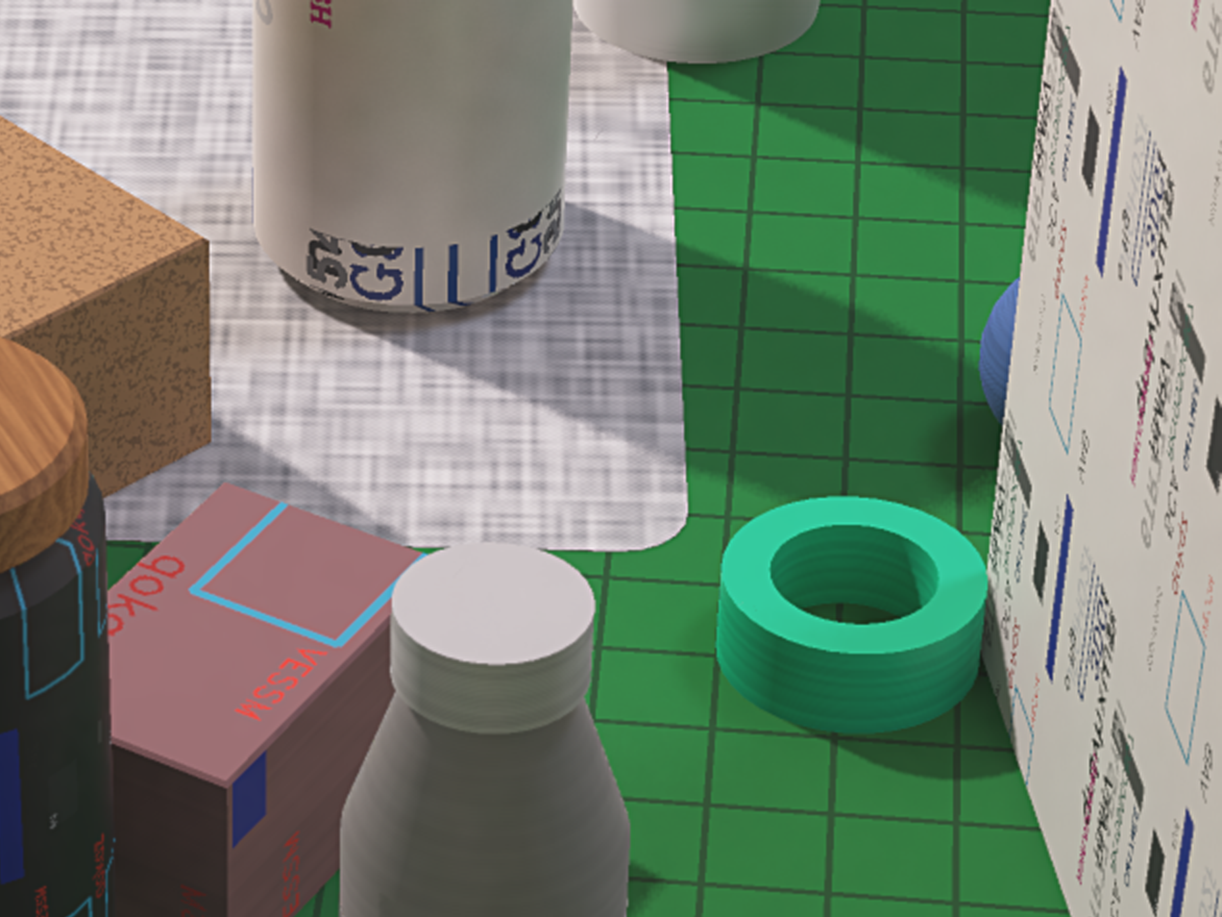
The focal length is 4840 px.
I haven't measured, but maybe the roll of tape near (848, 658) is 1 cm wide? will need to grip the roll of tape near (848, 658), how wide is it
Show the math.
Depth ≈ 91.4 cm
Edge pixels: (718, 606), (983, 623)
Span in the image = √((983 - 718)² + (623 - 606)²) = 266 px
Actual span = depth · span in the image / focal length = 91.4 · 266 / 4840 = 5.0 cm
